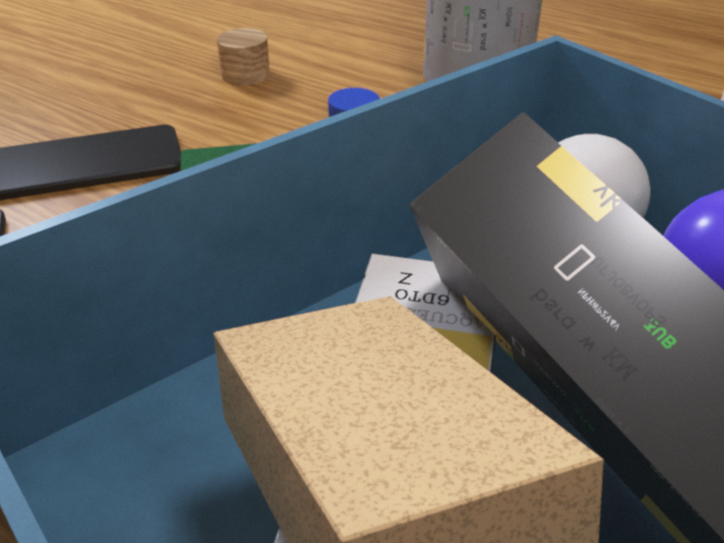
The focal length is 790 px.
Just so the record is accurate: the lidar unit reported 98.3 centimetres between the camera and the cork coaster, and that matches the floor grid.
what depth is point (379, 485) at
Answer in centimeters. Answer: 20.2
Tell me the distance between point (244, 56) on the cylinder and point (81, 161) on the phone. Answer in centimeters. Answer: 18.7
